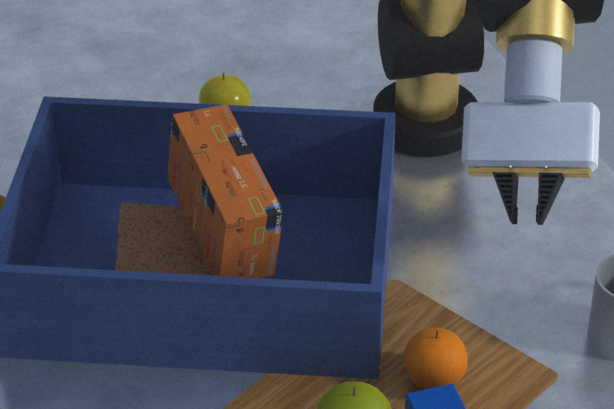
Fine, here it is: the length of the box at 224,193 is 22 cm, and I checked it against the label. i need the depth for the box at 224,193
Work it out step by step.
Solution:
Actual size ~ 22.0 cm (from the question)
Opposite edges: (186, 112), (263, 276)
Size in the image = sqrt((263 - 186)**2 + (276 - 112)**2) = 181 px
Focal length ~ 1600 px
Distance = focal length * actual size / size in the image = 1600 * 22.0 / 181 = 194.5 cm
